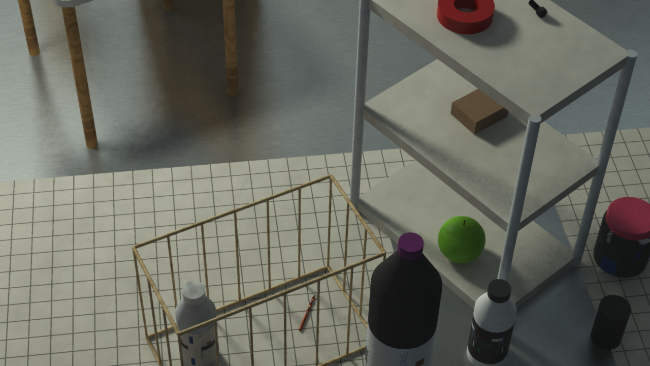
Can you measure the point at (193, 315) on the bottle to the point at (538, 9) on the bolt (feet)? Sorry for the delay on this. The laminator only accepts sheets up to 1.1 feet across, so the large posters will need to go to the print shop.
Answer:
1.9 feet.
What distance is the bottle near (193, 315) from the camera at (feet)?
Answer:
5.3 feet.
